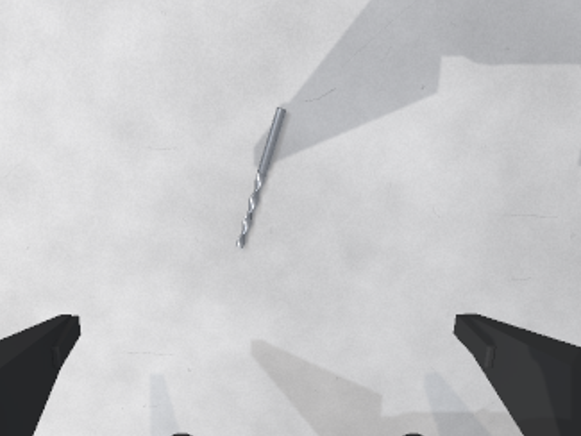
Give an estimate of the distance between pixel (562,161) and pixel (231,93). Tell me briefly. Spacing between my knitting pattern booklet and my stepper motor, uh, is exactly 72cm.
About 12.1cm.

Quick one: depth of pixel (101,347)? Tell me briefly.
Somewhere near 20.4cm.

